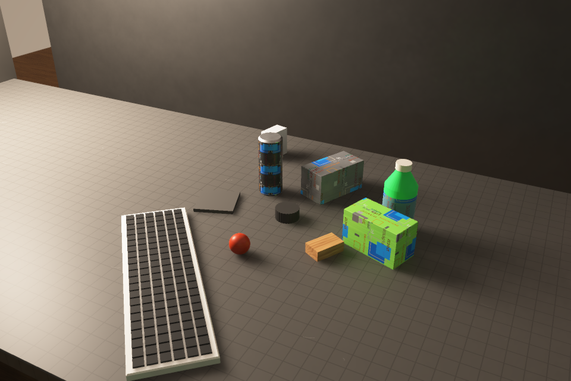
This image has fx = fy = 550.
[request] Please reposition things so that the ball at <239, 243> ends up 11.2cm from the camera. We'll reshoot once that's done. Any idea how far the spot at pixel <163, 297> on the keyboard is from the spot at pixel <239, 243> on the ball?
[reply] approx. 17.6cm
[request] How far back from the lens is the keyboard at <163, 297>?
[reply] approx. 89.3cm
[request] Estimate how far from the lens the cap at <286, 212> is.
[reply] approx. 111.5cm
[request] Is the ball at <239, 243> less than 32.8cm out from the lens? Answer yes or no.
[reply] no
